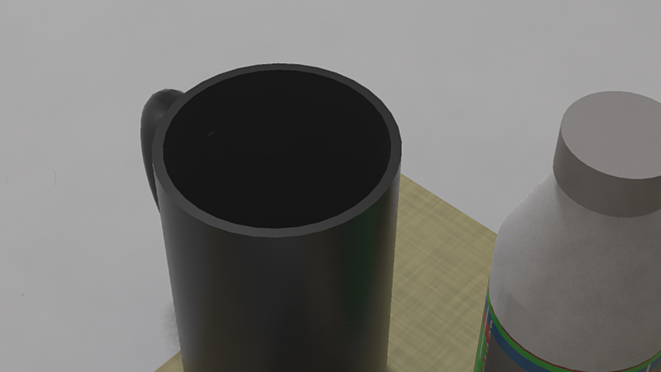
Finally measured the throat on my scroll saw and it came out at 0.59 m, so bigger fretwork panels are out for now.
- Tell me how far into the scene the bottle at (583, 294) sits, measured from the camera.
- 0.282 m
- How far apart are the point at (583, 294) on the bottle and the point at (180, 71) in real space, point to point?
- 0.277 m
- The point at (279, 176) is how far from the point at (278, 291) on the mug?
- 0.07 m
